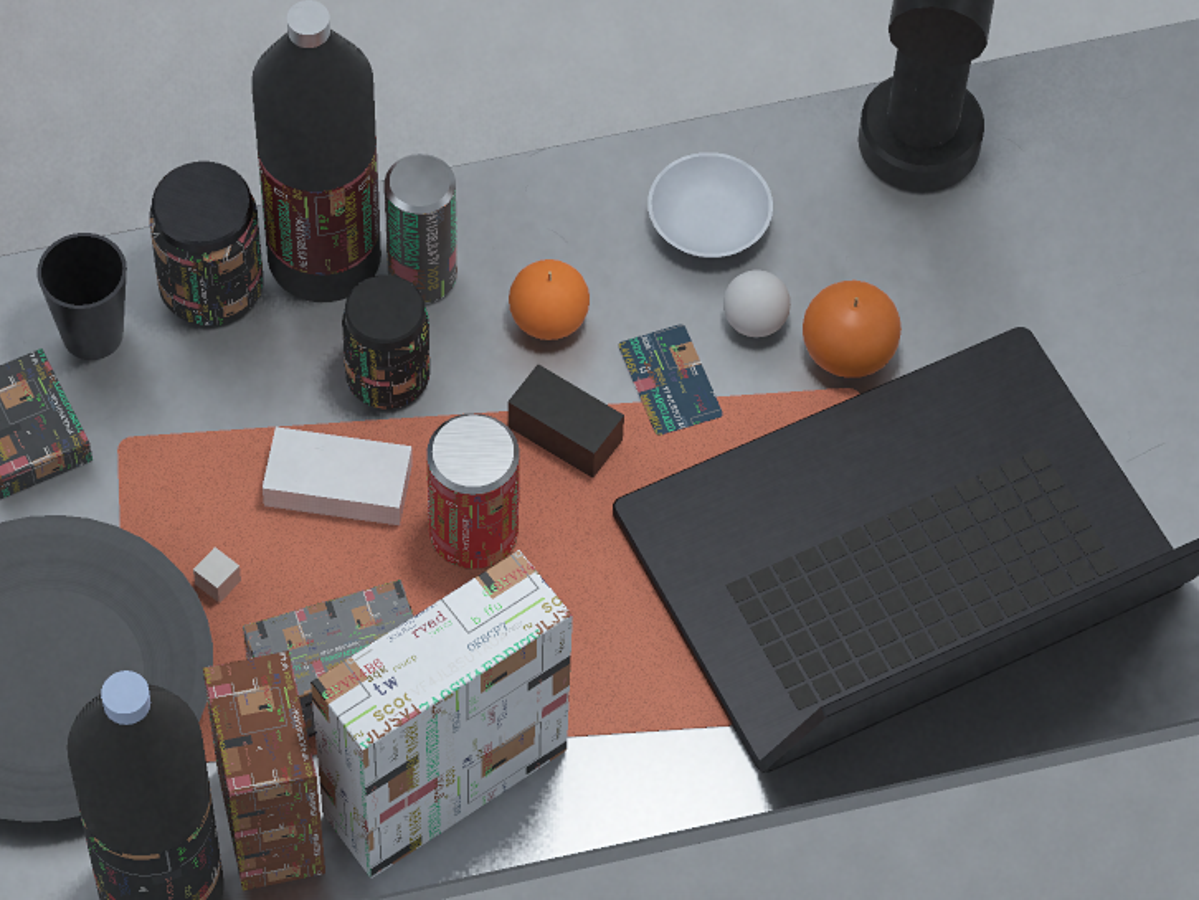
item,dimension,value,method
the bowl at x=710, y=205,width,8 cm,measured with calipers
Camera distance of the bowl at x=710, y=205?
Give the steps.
Actual span ≈ 8.0 cm (as stated)
Edges: (648, 204), (772, 204)
Span in pixels = 772 - 648 = 124 px
Focal length ≈ 3810 px
Depth = focal length × actual span / span in pixels = 3810 × 8.0 / 124 = 245.8 cm
